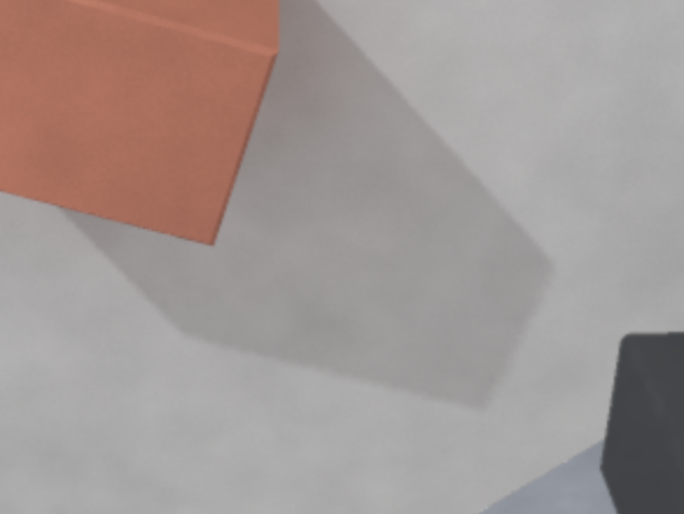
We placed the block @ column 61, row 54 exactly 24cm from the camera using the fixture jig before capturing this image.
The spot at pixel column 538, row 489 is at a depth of 120.1cm.
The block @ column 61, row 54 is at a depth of 24cm.
